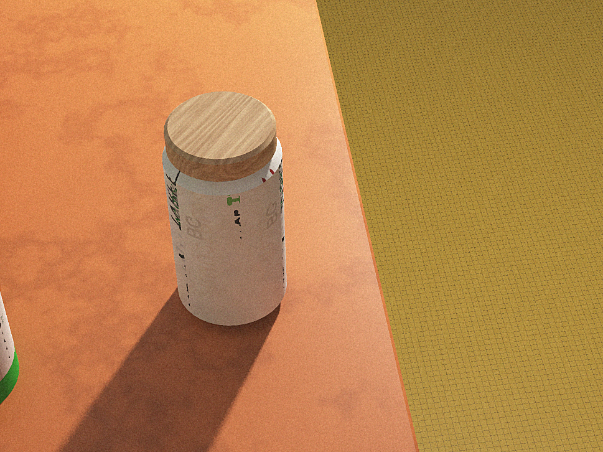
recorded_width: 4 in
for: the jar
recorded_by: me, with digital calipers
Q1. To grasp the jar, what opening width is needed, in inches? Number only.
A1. 4

